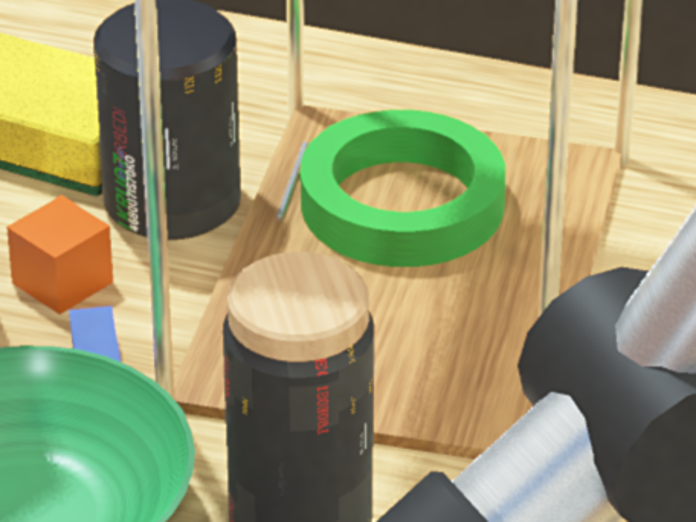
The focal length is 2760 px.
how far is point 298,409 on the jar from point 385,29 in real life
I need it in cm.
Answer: 64 cm
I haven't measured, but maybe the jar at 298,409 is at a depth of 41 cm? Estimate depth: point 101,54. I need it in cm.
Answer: 141.5 cm
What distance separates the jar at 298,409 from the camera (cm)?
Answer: 119 cm
